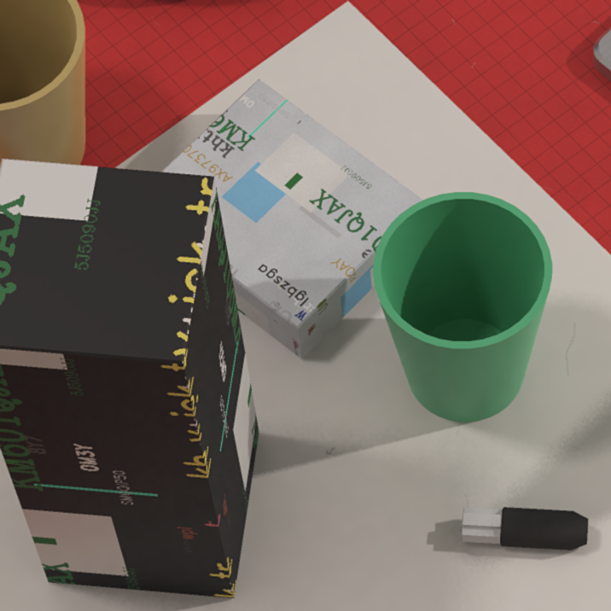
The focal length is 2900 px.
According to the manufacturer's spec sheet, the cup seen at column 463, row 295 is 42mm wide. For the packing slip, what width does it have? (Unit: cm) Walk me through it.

Actual size ≈ 4.2 cm (from the question)
So the width is 4.2 cm.
